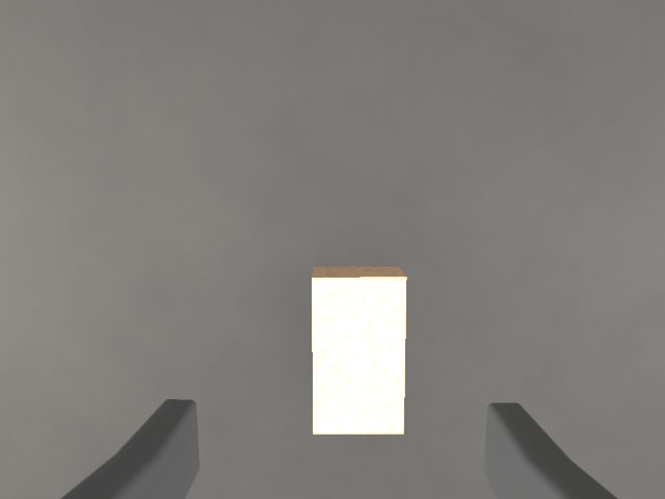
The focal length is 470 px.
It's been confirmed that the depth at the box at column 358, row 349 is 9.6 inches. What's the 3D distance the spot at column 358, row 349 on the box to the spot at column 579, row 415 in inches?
5.8

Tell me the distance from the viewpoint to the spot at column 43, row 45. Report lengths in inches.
10

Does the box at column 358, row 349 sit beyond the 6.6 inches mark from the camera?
Yes

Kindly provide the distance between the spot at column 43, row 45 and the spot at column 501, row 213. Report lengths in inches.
10.6

